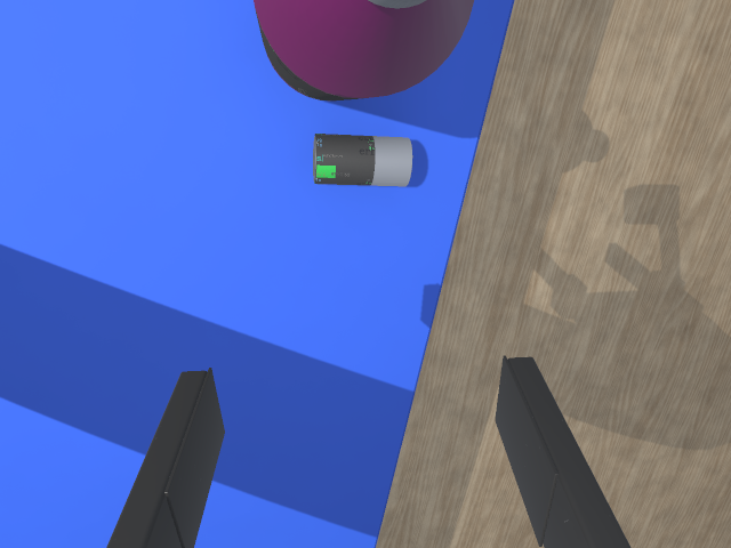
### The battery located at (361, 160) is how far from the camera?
26.4 cm

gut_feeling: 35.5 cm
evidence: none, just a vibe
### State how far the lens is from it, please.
26.4 cm

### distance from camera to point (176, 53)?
25.9 cm

